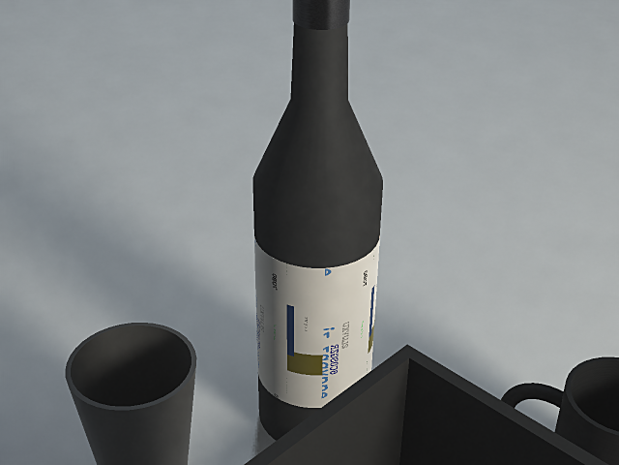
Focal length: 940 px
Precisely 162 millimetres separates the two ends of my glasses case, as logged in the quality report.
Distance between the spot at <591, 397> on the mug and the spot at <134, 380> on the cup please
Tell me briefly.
Straight line: 289 millimetres.
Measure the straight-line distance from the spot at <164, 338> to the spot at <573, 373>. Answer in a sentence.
It comes to 249 millimetres.
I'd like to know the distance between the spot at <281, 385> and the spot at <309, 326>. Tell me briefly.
Straight line: 56 millimetres.
